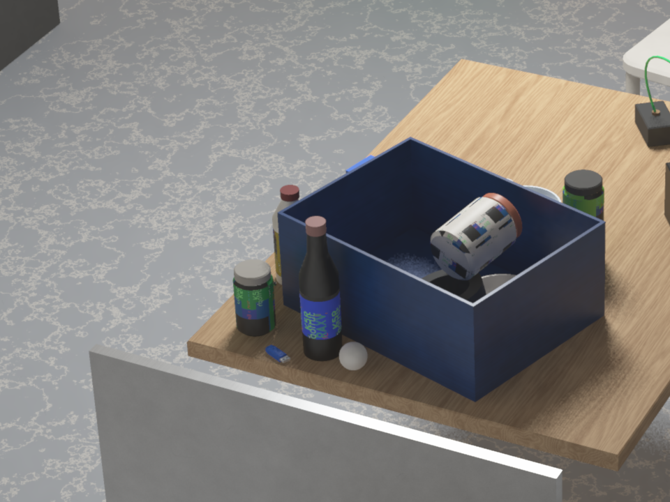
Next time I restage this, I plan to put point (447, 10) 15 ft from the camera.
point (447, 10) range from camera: 20.8 ft
